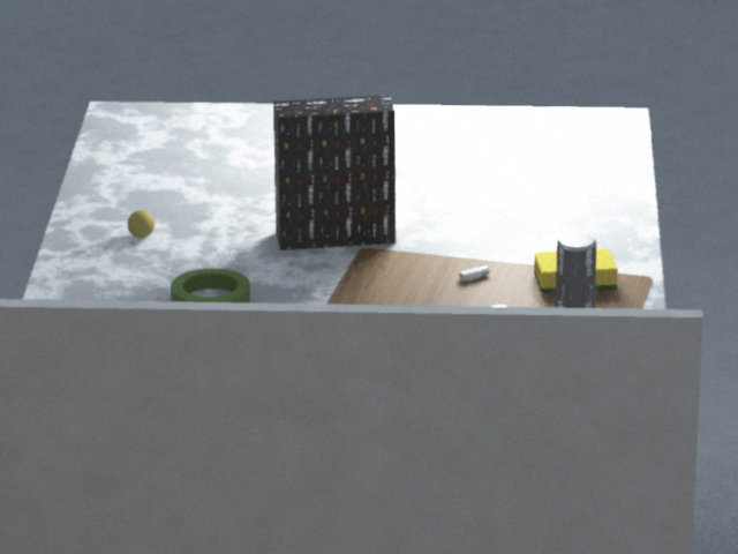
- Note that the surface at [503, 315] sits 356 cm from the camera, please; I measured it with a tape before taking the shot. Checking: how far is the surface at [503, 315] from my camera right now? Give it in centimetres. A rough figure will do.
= 356
